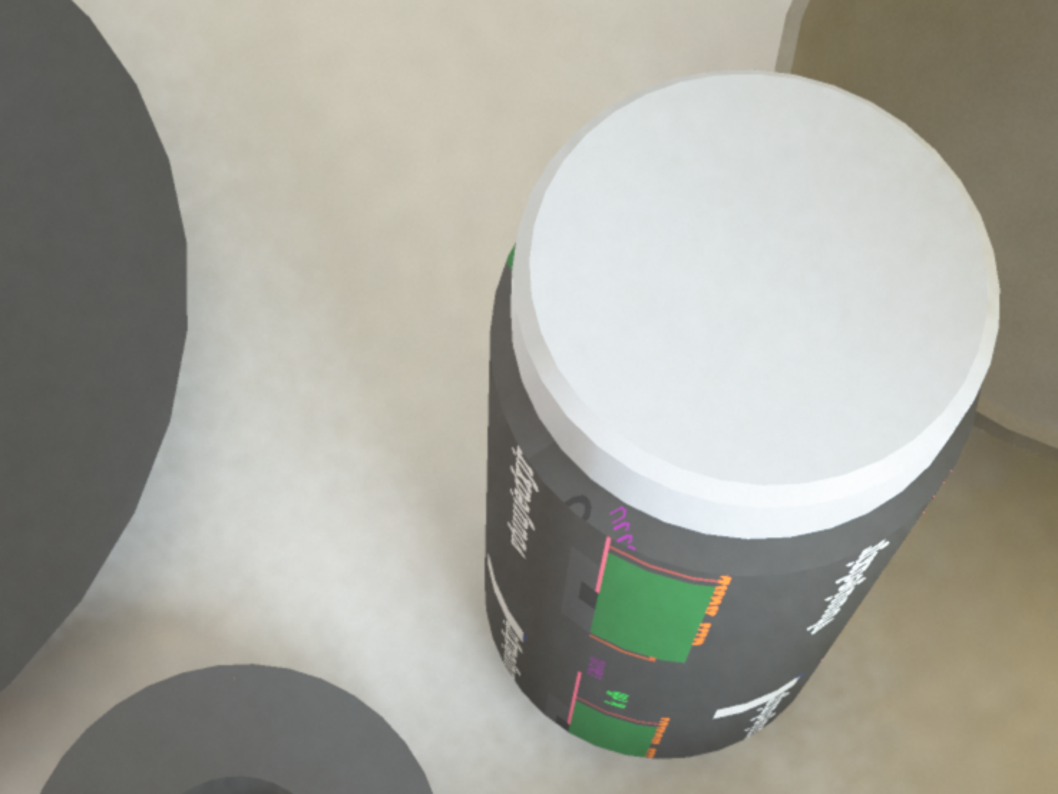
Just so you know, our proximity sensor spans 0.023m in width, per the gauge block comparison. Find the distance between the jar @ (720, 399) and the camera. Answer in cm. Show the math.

True span ≈ 6.1 cm
Edges: (491, 341), (937, 490)
Span in the image = √((937 - 491)² + (490 - 341)²) = 470 px
Focal length ≈ 1800 px
Depth = focal length × true span / span in the image = 1800 × 6.1 / 470 = 23.4 cm
